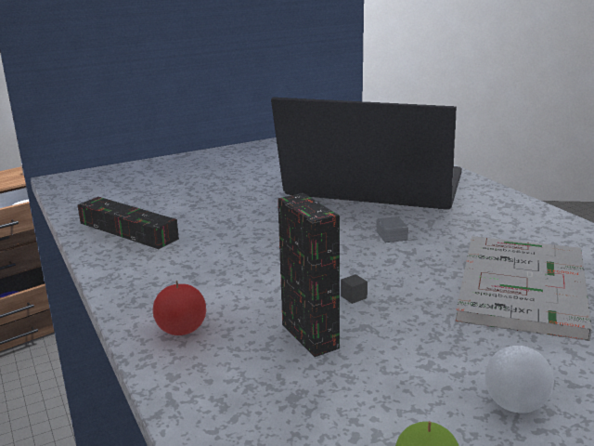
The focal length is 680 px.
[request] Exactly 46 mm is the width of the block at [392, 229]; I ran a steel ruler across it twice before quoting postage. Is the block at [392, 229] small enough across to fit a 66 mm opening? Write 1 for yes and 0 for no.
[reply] 1
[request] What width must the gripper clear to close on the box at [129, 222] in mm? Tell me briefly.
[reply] 48 mm wide.
